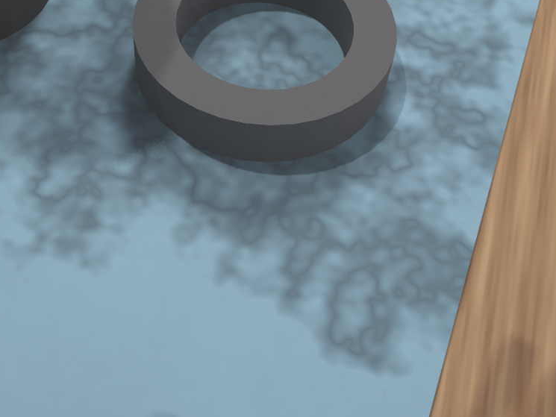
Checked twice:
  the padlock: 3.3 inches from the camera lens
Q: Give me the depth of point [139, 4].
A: 15 inches
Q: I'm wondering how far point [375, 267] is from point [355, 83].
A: 3 inches
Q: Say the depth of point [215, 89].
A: 14 inches
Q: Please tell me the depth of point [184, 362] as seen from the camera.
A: 12 inches
